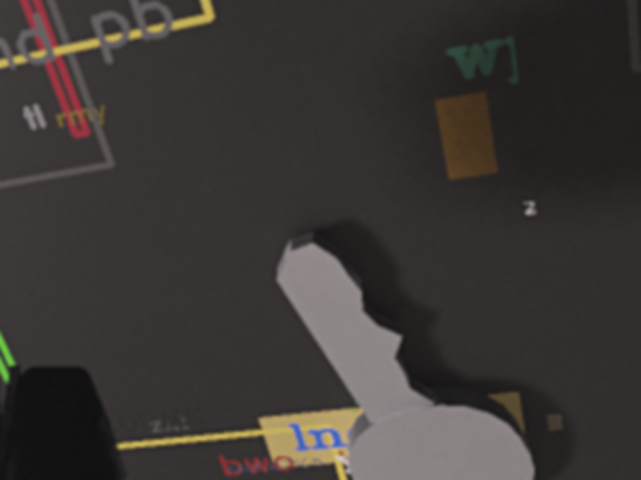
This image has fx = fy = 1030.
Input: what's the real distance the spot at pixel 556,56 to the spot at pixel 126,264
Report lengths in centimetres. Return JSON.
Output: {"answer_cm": 5}
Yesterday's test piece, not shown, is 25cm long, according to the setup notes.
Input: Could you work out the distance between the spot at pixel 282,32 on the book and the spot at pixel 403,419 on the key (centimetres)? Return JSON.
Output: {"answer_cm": 5}
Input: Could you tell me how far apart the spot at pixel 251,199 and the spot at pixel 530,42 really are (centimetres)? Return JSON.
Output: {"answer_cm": 3}
